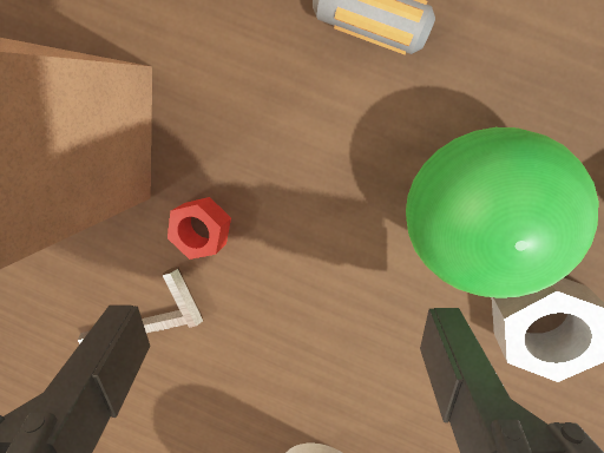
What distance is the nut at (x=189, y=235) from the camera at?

18.6 cm

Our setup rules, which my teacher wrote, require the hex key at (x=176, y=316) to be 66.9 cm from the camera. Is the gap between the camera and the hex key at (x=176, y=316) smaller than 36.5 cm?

Yes

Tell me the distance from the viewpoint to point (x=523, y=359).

15.7 cm

